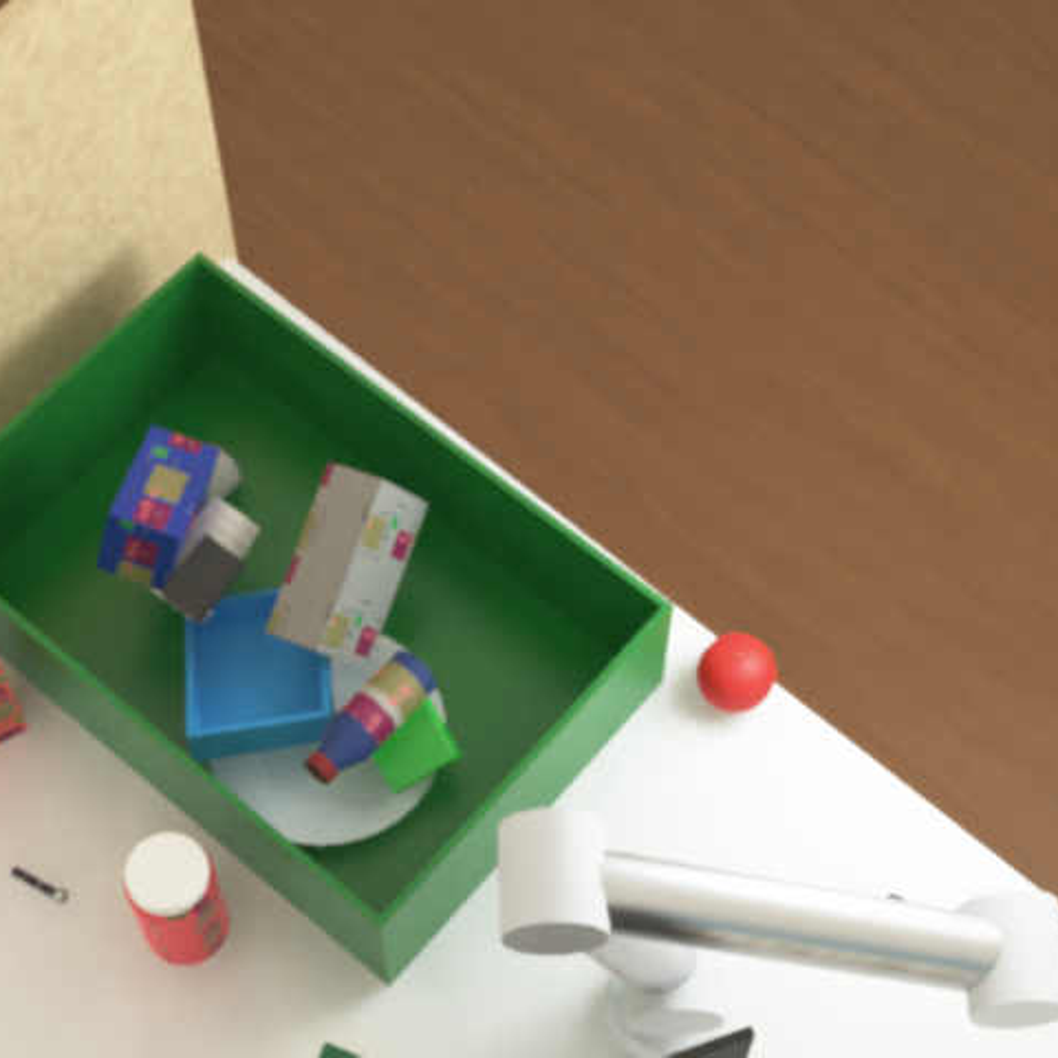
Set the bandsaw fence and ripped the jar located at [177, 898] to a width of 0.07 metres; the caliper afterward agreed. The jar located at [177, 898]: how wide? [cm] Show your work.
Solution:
Physical size = 7.0 cm (given)
Answer: 7.0 cm
